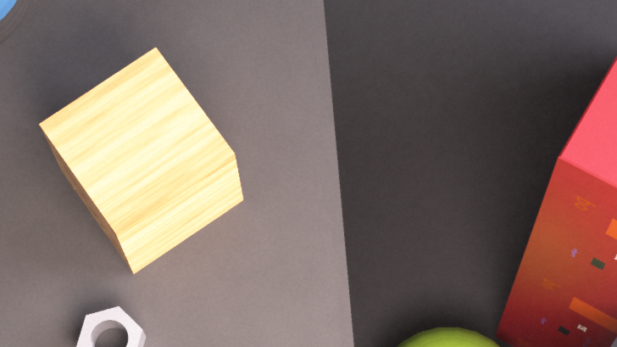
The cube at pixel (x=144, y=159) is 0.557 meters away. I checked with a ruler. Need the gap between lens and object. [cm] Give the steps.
Depth ≈ 55.7 cm, as given
So the depth is 55.7 cm.
